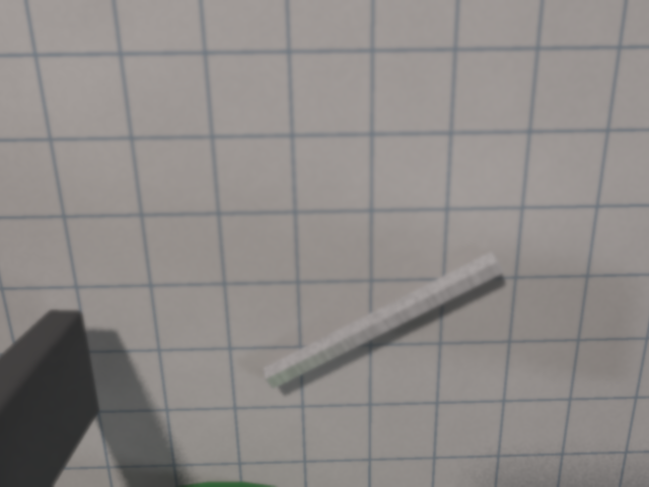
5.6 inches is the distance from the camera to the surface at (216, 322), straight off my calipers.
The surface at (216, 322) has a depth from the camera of 5.6 inches.
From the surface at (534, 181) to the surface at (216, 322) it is 3.2 inches.
